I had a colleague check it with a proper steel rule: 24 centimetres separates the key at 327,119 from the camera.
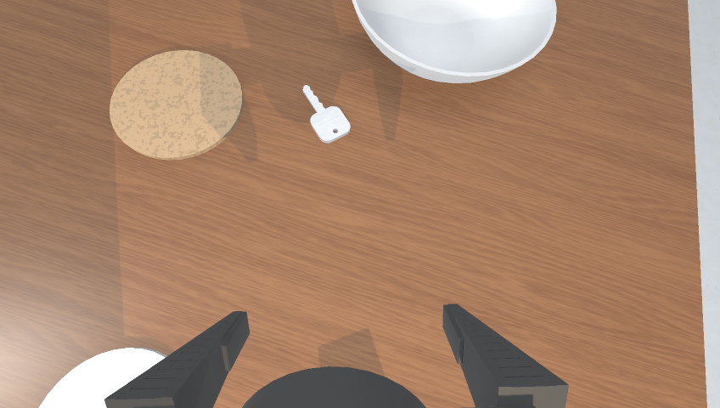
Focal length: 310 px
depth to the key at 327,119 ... 24 centimetres
